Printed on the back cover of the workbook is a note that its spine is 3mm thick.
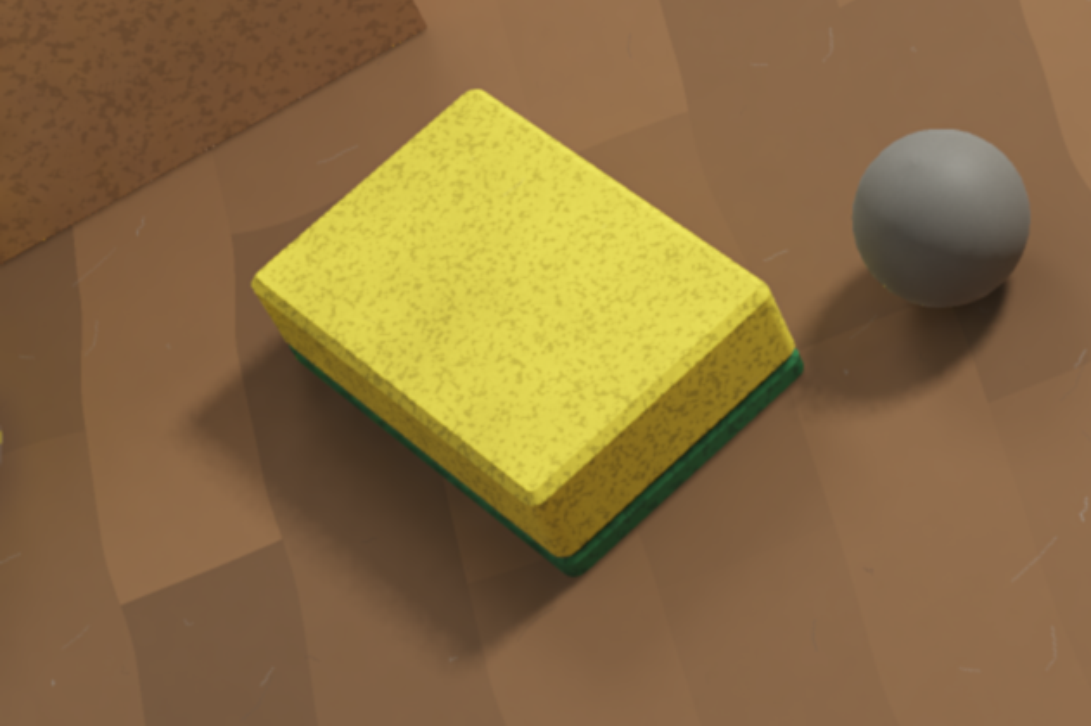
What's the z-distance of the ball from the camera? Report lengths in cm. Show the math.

Physical size ≈ 3.5 cm
Edges: (853, 218), (1029, 218)
Size in the image = 1029 - 853 = 176 px
Focal length ≈ 3890 px
Depth = focal length × physical size / size in the image = 3890 × 3.5 / 176 = 77.4 cm
